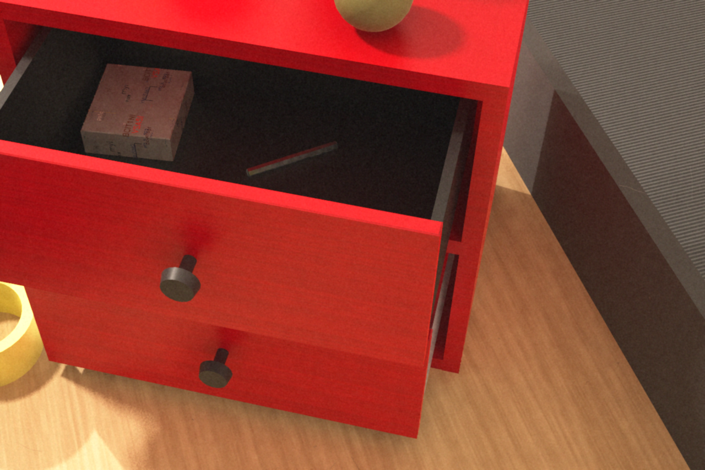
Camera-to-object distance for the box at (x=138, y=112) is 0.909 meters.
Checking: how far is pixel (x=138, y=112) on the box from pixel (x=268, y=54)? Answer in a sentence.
Taking depth into account, pixel (x=138, y=112) on the box and pixel (x=268, y=54) are 0.191 meters apart.
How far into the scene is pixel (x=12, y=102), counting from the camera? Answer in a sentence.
Pixel (x=12, y=102) sits 0.793 meters from the camera.
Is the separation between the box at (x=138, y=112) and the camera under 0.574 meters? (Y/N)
N
